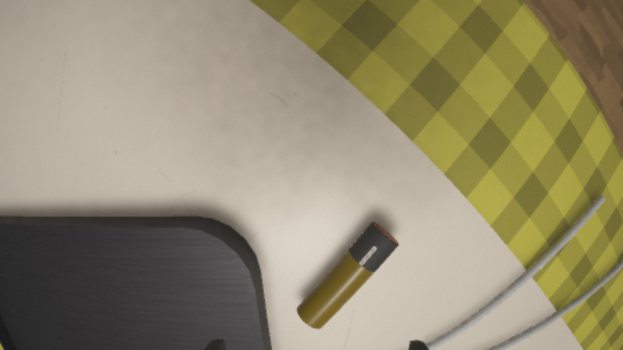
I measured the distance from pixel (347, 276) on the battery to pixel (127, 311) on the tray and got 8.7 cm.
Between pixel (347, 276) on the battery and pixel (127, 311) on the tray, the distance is 8.7 cm.
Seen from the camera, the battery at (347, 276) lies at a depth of 8.8 cm.
